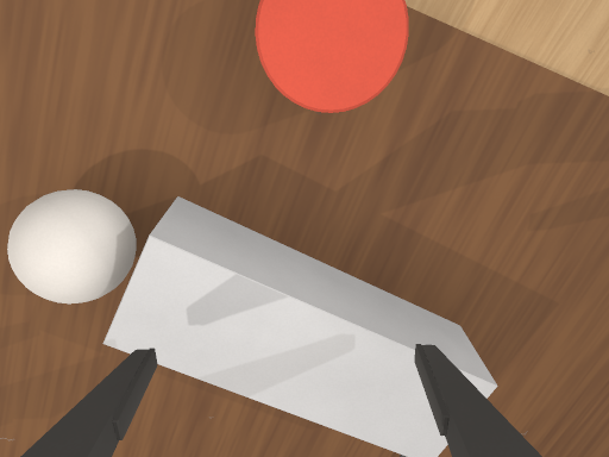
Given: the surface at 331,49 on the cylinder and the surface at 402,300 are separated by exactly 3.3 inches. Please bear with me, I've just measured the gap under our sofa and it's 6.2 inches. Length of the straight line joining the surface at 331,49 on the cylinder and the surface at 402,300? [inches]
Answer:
3.3 inches.
